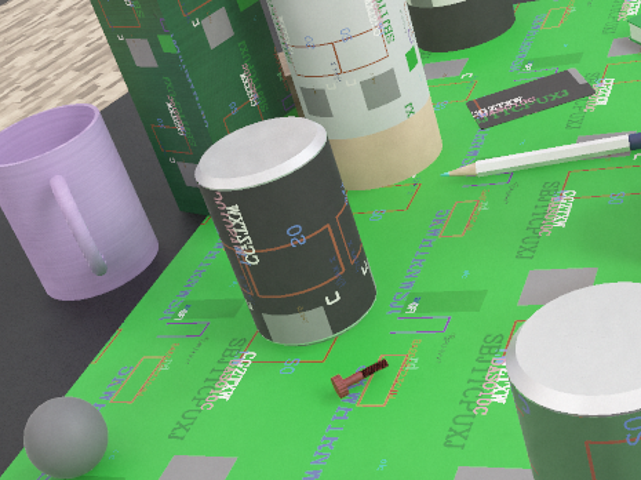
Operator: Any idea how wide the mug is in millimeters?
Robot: That'd be about 83 mm.
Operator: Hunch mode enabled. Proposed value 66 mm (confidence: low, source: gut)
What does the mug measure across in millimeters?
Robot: Something like 83 mm.
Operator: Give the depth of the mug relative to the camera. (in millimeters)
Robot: 657 mm.
